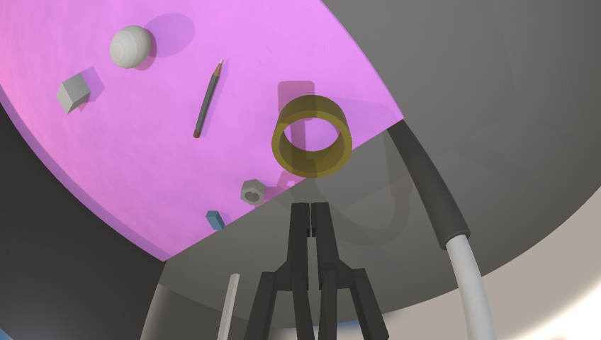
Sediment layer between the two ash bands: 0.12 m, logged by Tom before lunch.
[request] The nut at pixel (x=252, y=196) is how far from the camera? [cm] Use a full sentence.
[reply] The nut at pixel (x=252, y=196) has a depth from the camera of 36.3 centimeters.
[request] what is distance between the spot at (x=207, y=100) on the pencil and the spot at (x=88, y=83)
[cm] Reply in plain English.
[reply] Straight-line distance, the spot at (x=207, y=100) on the pencil to the spot at (x=88, y=83): 25.9 centimeters.
